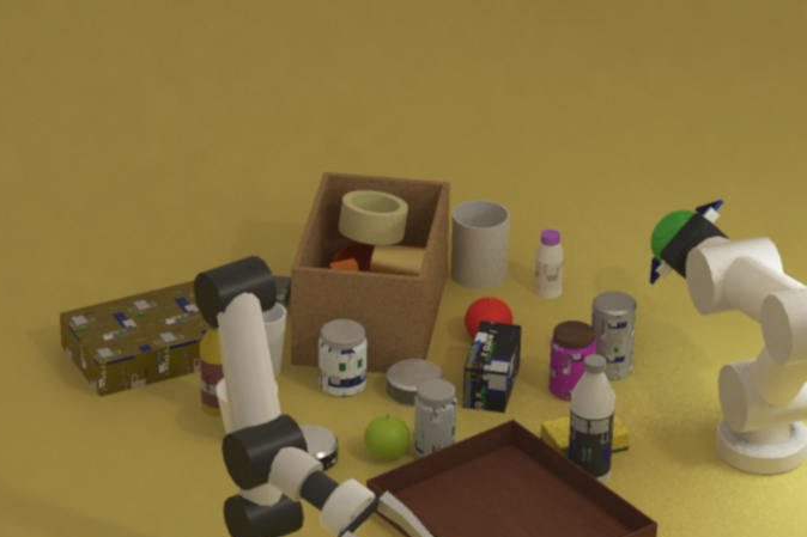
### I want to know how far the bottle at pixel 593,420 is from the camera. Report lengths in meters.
4.27m

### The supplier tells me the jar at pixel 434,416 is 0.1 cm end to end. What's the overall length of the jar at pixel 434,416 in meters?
Roughly 0.1m. The 0.1 cm figure must have the wrong number or unit.

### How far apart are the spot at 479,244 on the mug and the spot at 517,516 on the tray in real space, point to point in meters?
0.62m

